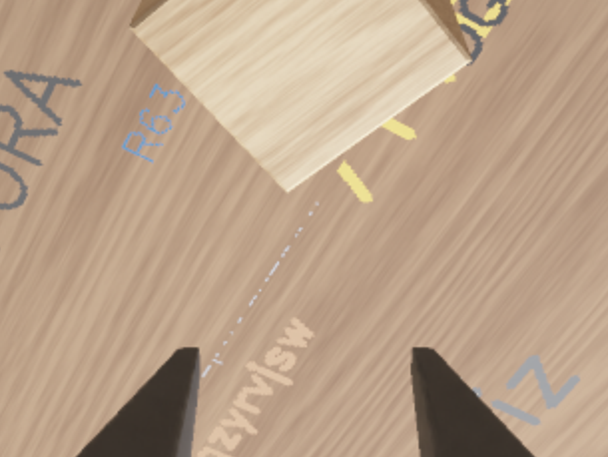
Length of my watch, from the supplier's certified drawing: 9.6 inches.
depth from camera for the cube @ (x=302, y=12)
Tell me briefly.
It's 7.9 inches away.
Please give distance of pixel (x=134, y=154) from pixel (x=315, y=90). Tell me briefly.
Roughly 3.3 inches in a straight line.
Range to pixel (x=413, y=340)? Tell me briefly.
Looks like 12.2 inches.
